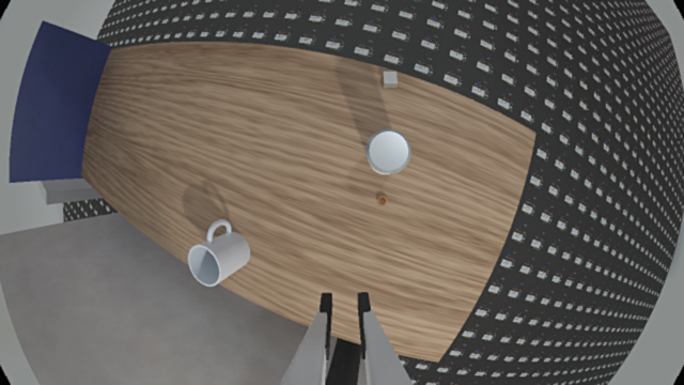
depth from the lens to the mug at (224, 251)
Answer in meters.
0.37 metres.
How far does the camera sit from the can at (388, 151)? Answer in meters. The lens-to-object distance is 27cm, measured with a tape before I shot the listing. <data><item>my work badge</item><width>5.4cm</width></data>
0.27 metres.
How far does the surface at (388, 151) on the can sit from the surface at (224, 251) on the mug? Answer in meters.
0.319 metres.
